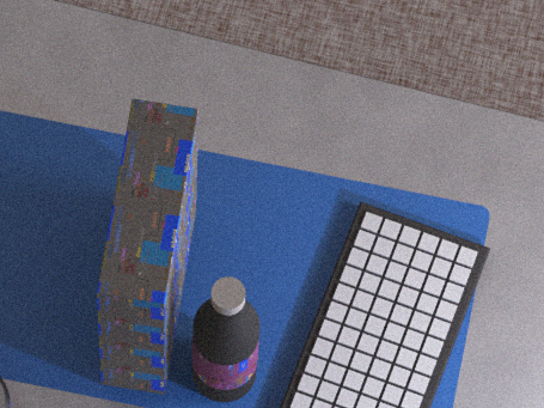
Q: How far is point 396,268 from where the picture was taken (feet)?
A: approx. 11.4 ft
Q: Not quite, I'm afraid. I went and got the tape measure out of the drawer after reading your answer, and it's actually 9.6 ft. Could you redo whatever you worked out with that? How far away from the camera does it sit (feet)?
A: 9.6 ft
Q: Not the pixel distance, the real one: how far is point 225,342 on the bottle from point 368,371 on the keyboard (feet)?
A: approx. 0.6 ft
